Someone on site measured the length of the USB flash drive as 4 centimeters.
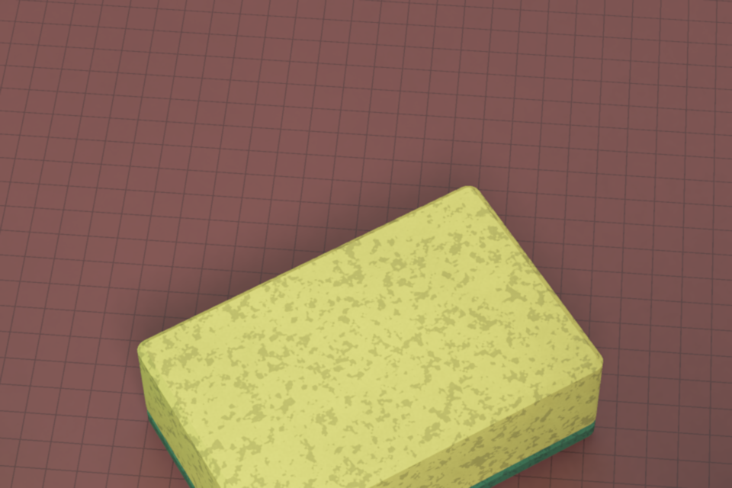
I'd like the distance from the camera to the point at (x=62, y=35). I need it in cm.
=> Looks like 83.2 centimeters.
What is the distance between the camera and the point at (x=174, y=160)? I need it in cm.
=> Estimated at 80.3 centimeters.
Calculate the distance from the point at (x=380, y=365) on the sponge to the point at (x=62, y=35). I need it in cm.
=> The distance is about 18.6 centimeters.
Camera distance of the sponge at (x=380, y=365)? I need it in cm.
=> That's 71.4 centimeters.
